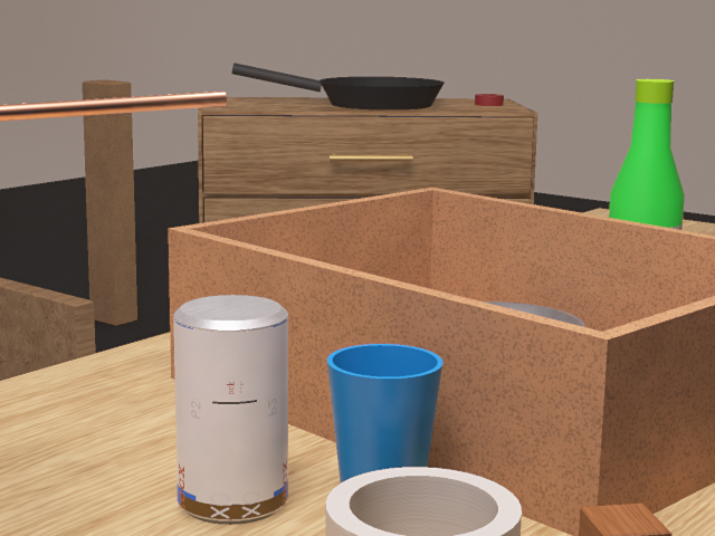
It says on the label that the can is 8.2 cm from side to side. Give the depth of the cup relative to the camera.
The camera is 89.4 cm from the cup.
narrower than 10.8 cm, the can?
yes
